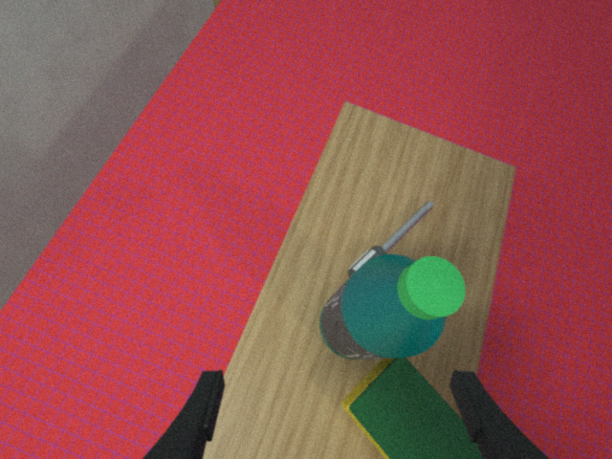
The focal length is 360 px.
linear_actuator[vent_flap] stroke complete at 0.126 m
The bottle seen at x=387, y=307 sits 0.197 m from the camera.
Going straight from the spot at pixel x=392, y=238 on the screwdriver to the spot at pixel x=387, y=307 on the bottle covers 0.177 m.
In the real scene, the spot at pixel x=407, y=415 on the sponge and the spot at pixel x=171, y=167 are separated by 0.328 m, point to point.
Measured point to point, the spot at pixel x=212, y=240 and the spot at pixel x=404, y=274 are 0.232 m apart.
